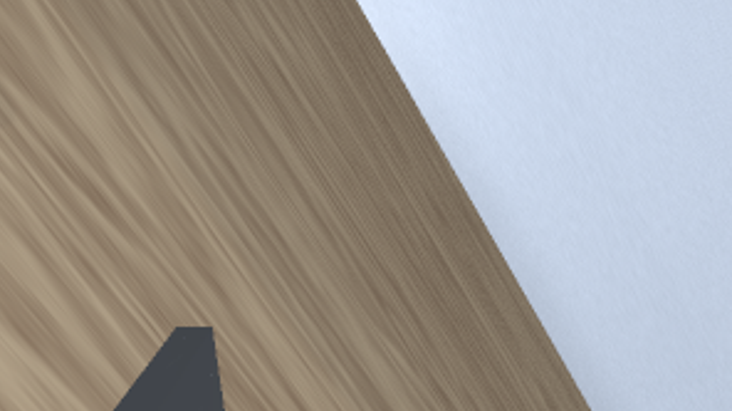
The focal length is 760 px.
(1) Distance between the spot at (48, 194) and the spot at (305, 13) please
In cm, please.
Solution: A straight line from the spot at (48, 194) to the spot at (305, 13) would be 37 cm long.
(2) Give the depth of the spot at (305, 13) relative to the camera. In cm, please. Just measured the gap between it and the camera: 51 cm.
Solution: The spot at (305, 13) sits 51 cm from the camera.
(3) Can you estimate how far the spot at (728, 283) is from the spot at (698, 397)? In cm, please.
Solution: The direct distance between the spot at (698, 397) and the spot at (728, 283) works out to 15 cm.
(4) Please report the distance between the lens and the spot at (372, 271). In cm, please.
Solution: The spot at (372, 271) has a depth from the camera of 39 cm.
